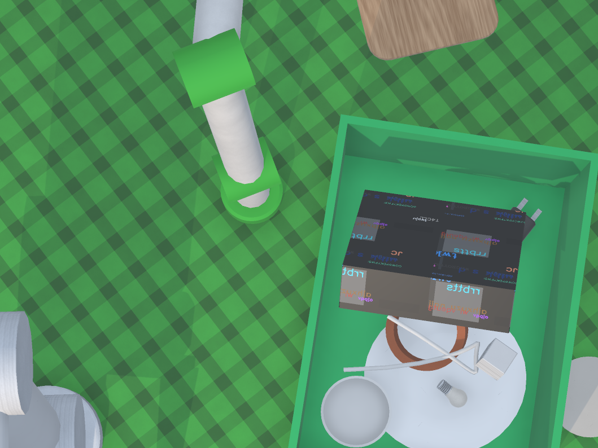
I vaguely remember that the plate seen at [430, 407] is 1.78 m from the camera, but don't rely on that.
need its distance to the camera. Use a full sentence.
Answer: The distance from the camera to the plate seen at [430, 407] is 2.15 m.
